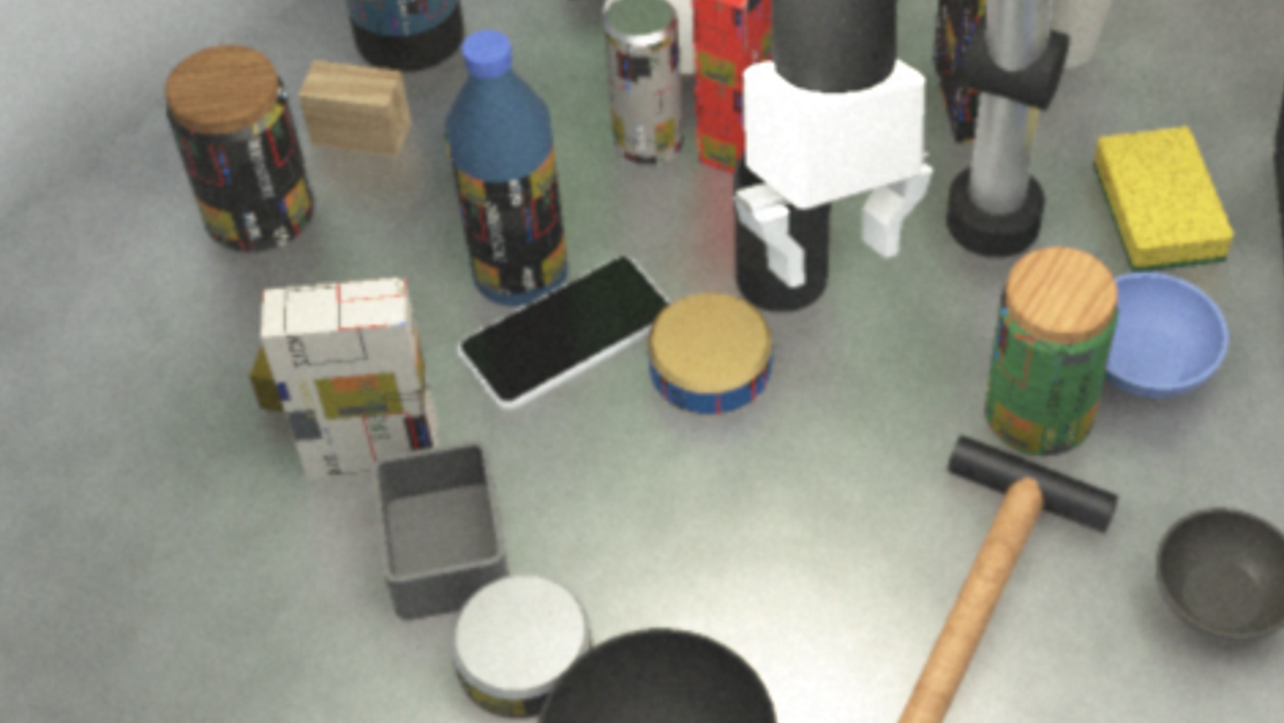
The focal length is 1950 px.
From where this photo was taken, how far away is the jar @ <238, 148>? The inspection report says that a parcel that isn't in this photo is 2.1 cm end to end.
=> About 132.7 cm from the camera.
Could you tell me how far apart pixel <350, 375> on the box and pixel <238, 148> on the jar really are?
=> I'd say 21.4 cm.
